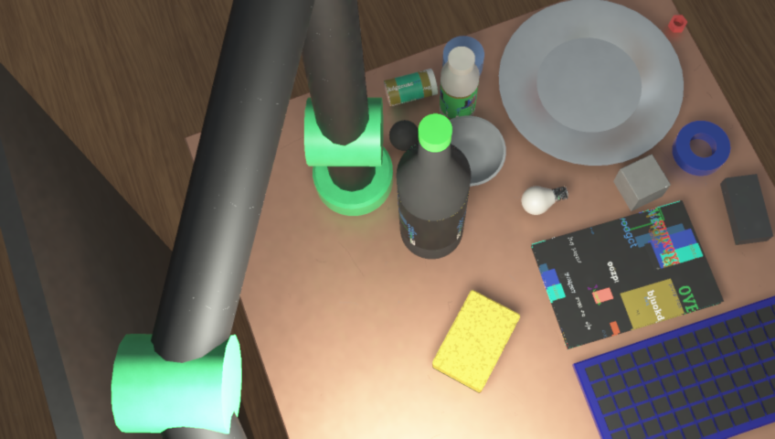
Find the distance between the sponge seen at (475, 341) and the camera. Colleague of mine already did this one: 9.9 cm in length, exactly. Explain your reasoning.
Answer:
Real size: about 9.9 cm (from the question)
Opposite edges: (454, 380), (496, 303)
Size in pixels = sqrt((496 - 454)^2 + (380 - 303)^2) = 88 px
Focal length: about 950 px
Depth = focal length * real size / size in pixels = 950 * 9.9 / 88 = 106.9 cm
